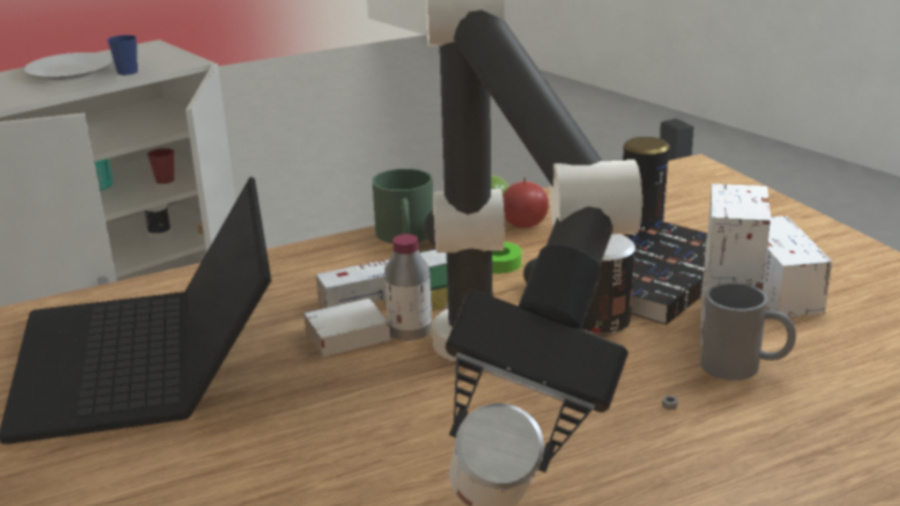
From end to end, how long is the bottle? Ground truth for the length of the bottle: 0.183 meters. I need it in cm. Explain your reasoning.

Real size ≈ 18.3 cm (as stated)
There's nothing to calculate: the length is 18.3 cm.
